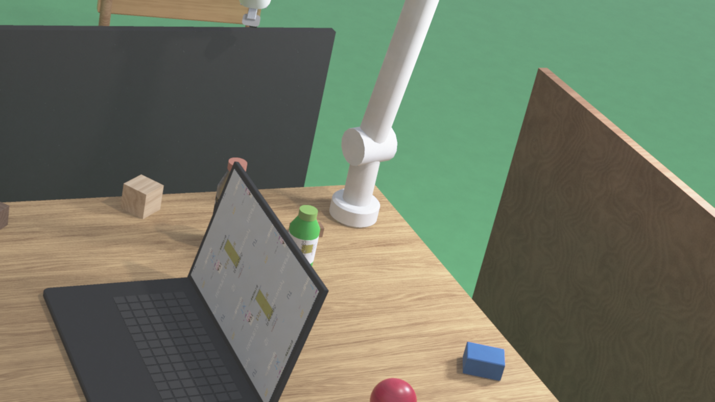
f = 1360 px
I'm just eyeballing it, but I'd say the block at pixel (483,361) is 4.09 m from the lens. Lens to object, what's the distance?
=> 2.05 m
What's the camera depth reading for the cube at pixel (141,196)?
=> 2.25 m
